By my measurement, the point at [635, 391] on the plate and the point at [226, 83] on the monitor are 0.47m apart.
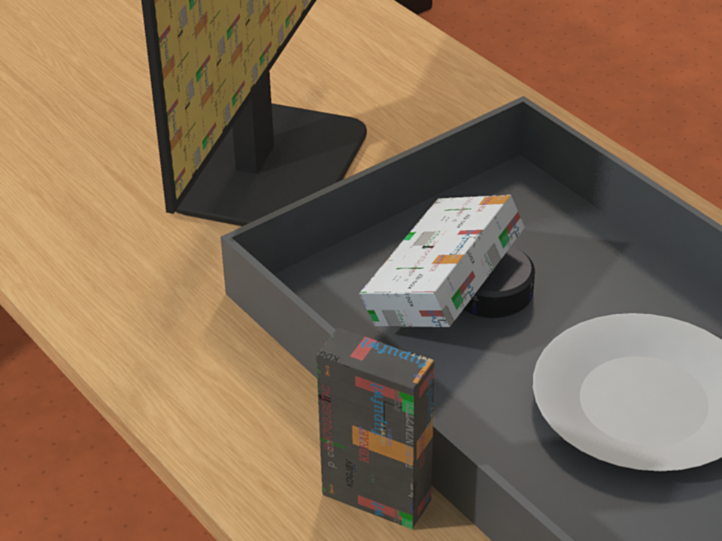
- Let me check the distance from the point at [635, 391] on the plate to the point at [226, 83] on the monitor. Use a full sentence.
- The segment joining the point at [635, 391] on the plate and the point at [226, 83] on the monitor has a length of 0.47m.
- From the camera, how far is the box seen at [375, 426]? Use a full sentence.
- The camera is separated from the box seen at [375, 426] by 1.24m.
